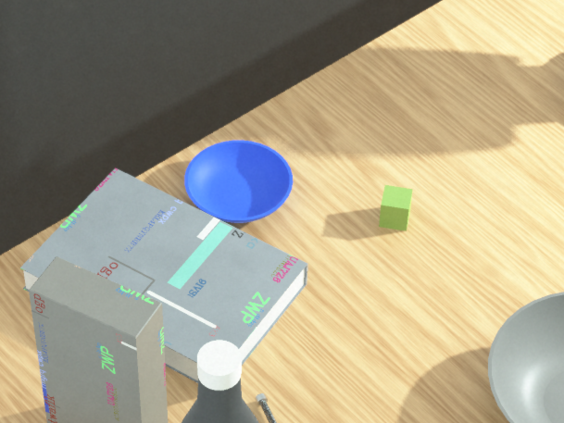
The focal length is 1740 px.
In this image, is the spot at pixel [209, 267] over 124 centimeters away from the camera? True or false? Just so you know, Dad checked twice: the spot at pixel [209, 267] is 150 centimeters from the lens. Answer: true
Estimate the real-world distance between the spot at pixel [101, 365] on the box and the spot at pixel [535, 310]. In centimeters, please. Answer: Going straight from the spot at pixel [101, 365] on the box to the spot at pixel [535, 310] covers 38 centimeters.
